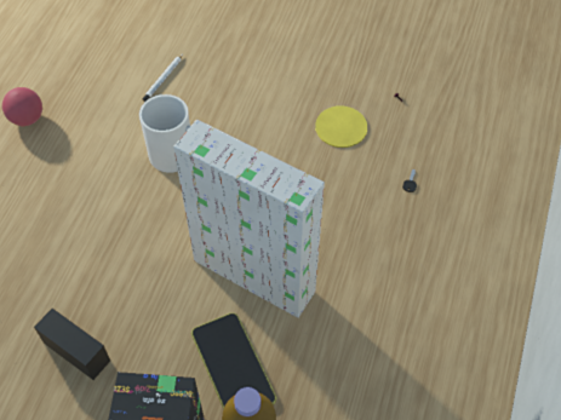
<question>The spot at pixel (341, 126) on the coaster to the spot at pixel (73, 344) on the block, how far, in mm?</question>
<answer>They're about 586 millimeters apart.</answer>
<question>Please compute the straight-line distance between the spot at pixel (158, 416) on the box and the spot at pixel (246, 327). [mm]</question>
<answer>Around 262 millimeters, point to point.</answer>
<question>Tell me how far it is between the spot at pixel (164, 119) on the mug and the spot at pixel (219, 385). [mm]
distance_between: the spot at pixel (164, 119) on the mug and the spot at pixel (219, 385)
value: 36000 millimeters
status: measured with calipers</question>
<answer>I think there's been a mix-up: it looks like 464 millimeters, not 36000 millimeters.</answer>
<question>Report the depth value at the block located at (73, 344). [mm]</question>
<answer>Roughly 1132 millimeters from the viewpoint.</answer>
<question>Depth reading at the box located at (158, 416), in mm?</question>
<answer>It's 977 millimeters away.</answer>
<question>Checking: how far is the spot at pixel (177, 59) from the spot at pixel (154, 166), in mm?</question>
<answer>approx 237 millimeters</answer>
